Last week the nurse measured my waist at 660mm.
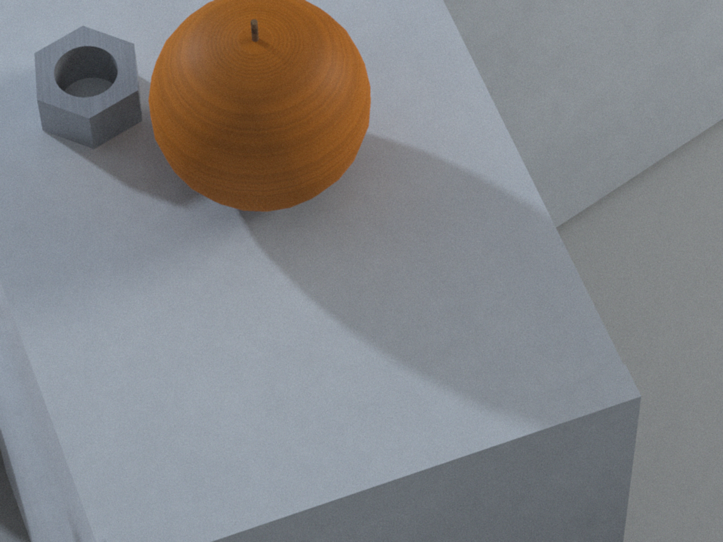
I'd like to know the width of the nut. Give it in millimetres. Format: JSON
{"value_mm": 39}

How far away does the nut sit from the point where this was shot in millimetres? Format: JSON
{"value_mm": 1150}

